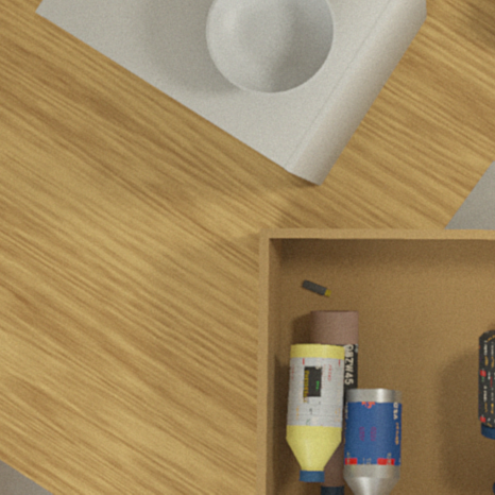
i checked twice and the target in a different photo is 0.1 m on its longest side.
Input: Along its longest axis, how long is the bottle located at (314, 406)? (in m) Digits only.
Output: 0.16
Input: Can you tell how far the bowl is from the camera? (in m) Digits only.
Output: 1.77
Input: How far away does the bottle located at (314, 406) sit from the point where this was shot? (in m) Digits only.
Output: 2.05
